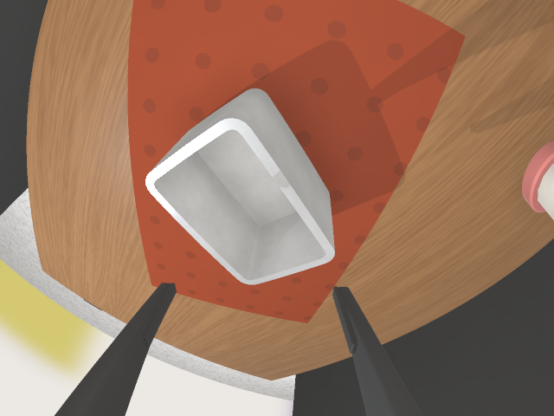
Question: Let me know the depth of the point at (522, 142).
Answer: 7.3 inches

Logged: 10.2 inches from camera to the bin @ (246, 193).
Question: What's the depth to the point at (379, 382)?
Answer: 2.7 inches

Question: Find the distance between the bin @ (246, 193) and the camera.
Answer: 10.2 inches

